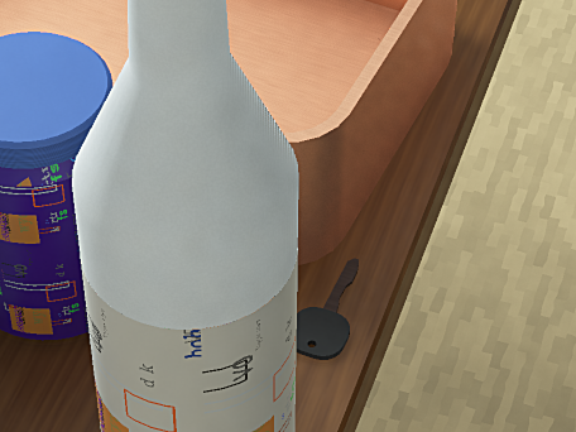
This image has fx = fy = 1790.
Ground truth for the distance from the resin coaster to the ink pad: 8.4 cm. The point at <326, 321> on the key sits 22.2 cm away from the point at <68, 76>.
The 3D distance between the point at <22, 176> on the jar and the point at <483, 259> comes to 151.4 cm.
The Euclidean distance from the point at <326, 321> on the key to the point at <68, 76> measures 22.2 cm.
